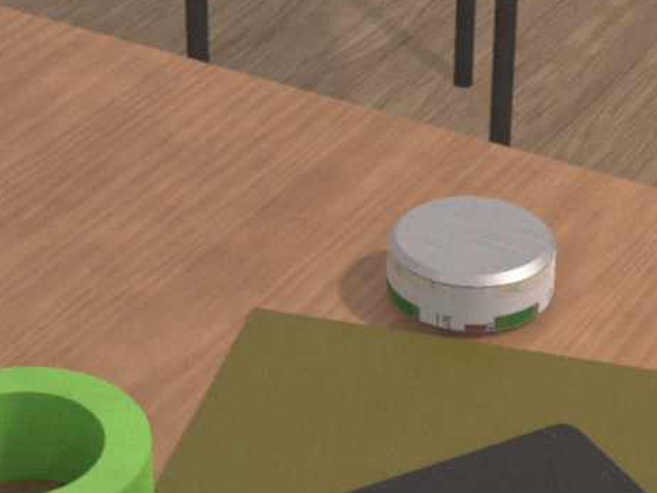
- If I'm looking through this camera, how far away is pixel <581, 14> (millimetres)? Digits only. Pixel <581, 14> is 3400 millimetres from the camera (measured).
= 3400
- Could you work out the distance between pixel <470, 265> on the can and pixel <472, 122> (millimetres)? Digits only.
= 2019
